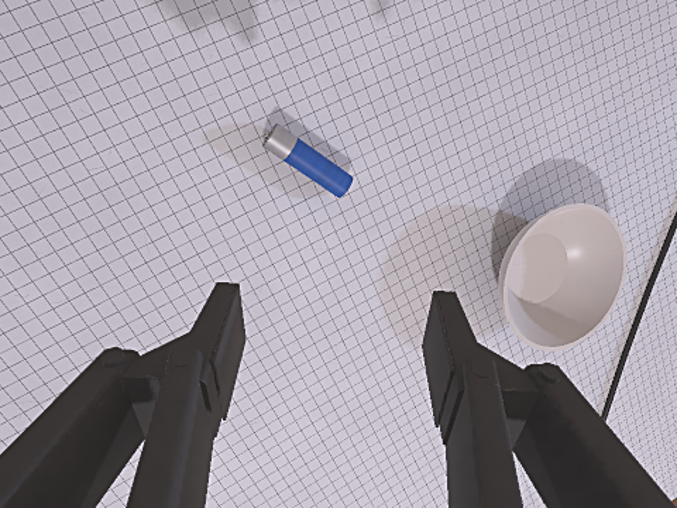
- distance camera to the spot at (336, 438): 11.6 inches
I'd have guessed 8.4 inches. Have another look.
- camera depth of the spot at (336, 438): 11.6 inches
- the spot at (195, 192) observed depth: 9.2 inches
